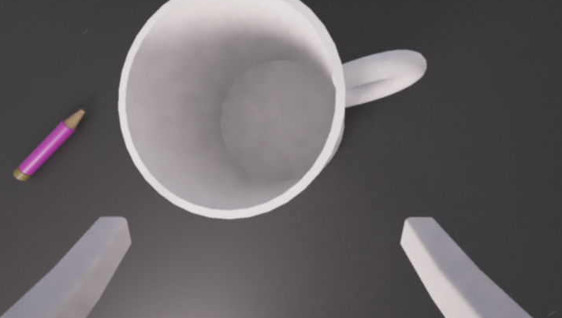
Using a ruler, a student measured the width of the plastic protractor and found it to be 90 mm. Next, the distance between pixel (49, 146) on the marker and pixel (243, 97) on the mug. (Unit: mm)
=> 160 mm
